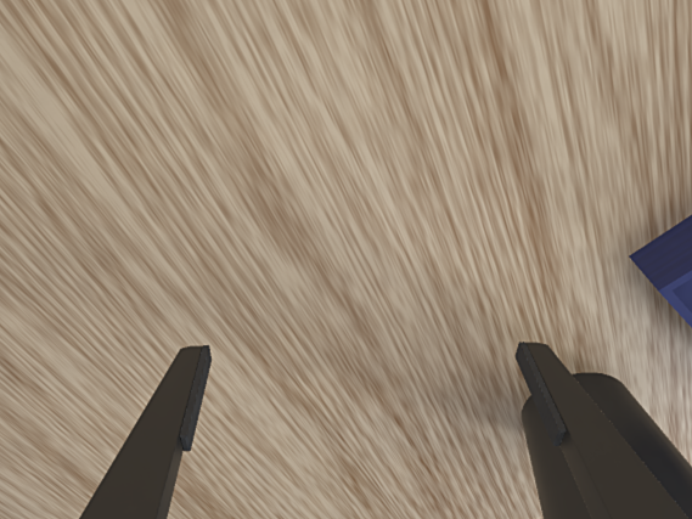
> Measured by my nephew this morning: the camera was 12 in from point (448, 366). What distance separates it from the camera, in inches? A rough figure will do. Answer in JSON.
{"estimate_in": 12}
